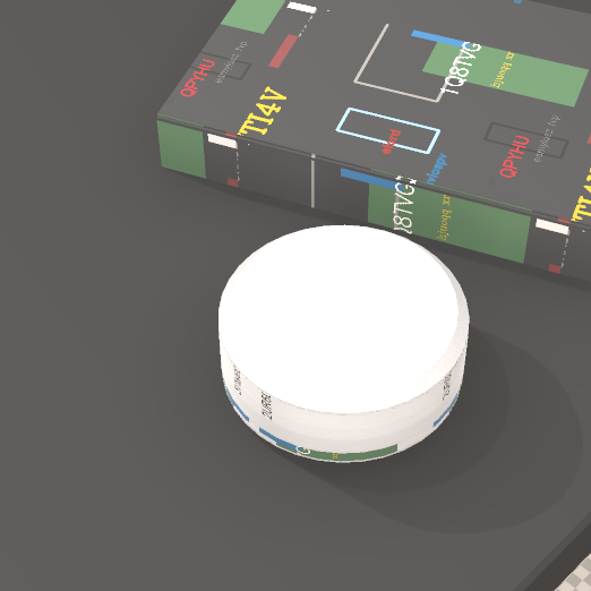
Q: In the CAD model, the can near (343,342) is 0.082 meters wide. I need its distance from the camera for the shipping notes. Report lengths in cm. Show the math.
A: Physical size ≈ 8.2 cm, as given
Edges: (220, 344), (467, 344)
Size in the image = 467 − 220 = 247 px
Focal length ≈ 1410 px
Distance from the camera = focal length × physical size ÷ size in the image = 1410 × 8.2 ÷ 247 = 46.8 cm
